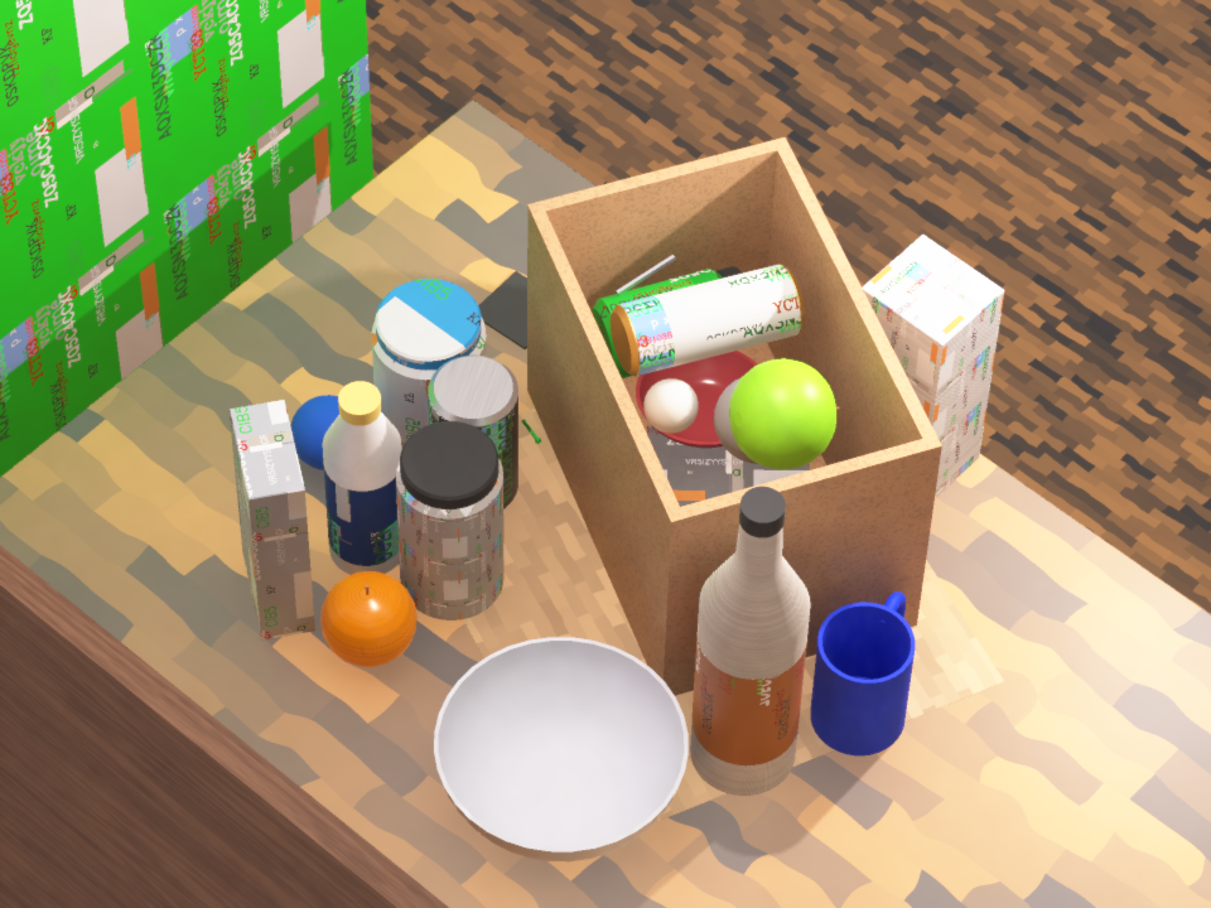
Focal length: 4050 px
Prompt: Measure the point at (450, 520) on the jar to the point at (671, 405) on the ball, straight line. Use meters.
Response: 0.19

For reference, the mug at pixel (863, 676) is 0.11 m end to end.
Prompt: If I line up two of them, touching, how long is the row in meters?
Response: 0.22

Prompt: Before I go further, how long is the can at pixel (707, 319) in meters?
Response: 0.14

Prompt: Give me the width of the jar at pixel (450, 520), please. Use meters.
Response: 0.07

